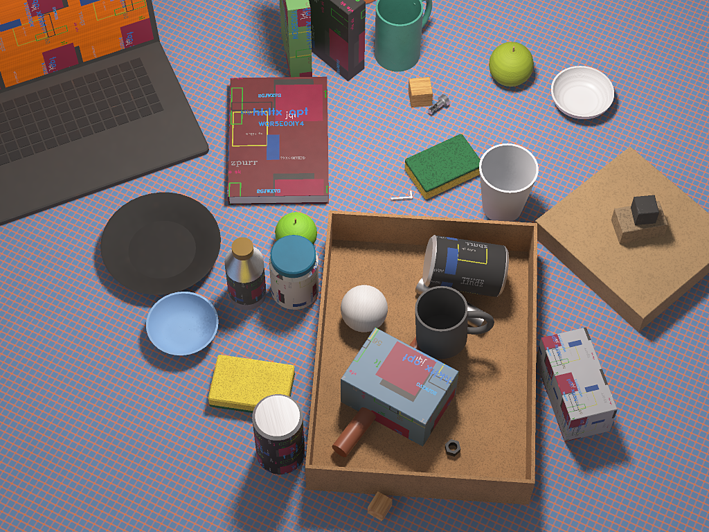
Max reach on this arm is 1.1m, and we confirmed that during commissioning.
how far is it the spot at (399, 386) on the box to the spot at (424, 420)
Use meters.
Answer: 0.06
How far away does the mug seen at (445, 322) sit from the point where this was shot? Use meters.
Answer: 2.15
